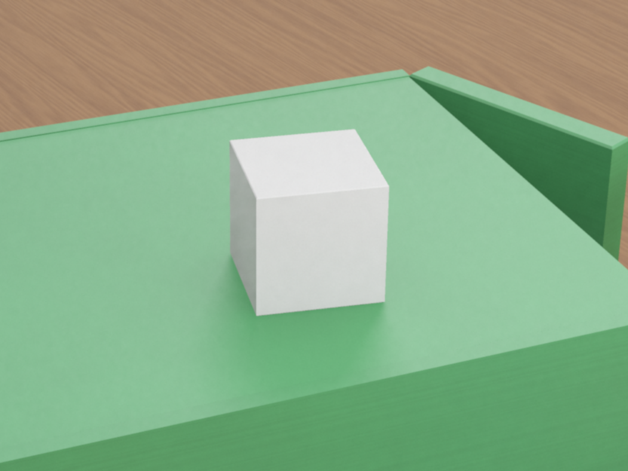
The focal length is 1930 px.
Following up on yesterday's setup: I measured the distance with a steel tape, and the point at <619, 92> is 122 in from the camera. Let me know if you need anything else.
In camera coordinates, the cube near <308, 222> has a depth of 26 in.
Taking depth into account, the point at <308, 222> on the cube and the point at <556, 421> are 5 in apart.
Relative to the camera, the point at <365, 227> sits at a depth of 27 in.
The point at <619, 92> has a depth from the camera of 122 in.
